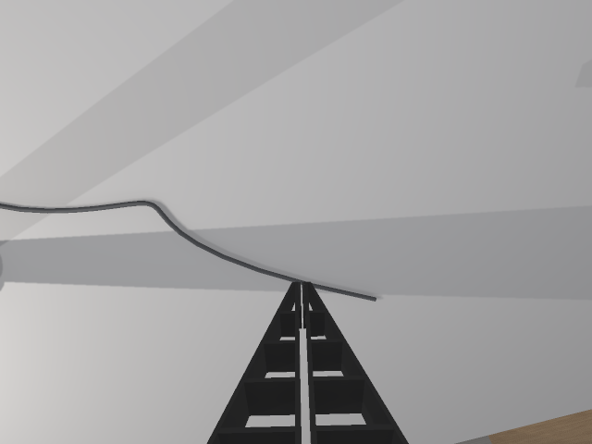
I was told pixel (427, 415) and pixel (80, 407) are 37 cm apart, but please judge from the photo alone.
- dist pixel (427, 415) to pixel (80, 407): 44 cm
